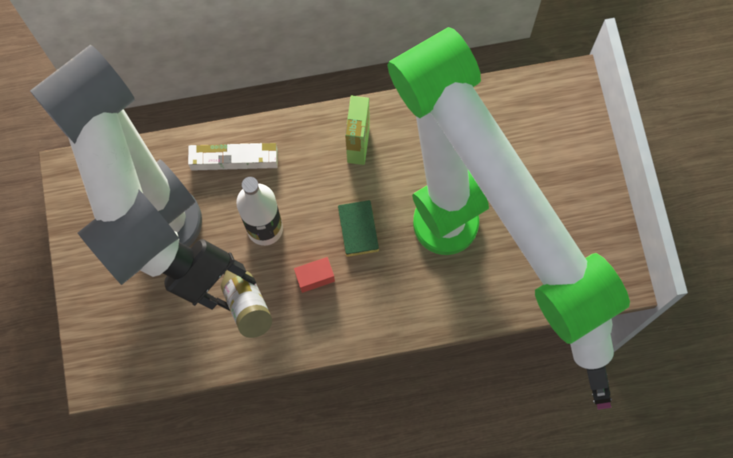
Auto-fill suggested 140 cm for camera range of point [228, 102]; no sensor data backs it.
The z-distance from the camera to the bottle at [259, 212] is 220 cm.
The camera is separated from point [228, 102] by 317 cm.
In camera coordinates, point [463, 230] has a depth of 237 cm.
